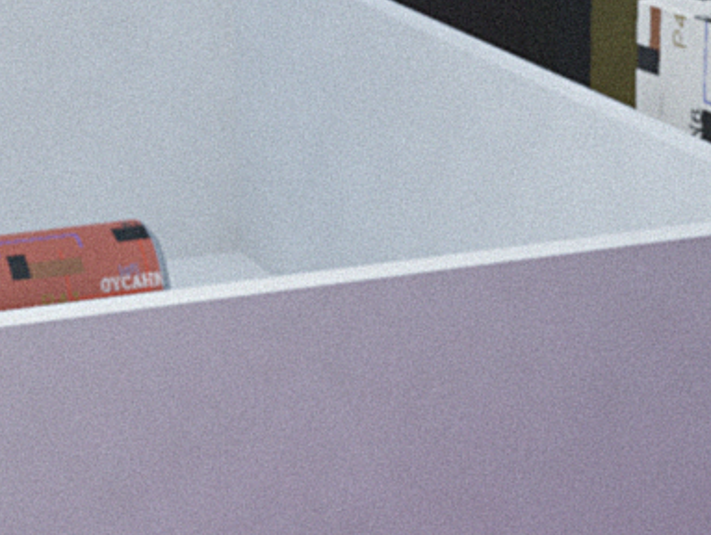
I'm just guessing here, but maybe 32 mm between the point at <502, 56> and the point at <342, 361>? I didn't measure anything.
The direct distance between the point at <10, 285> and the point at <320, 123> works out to 190 mm.
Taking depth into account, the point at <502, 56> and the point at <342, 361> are 338 mm apart.
